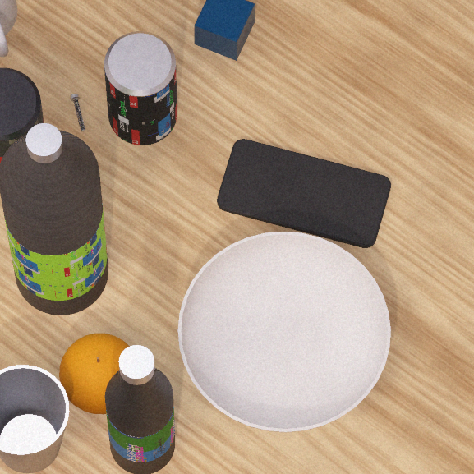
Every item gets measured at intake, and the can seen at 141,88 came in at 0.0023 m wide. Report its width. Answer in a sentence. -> It looks closer to 0.07 m, so I'd double-check that 0.0023 m.
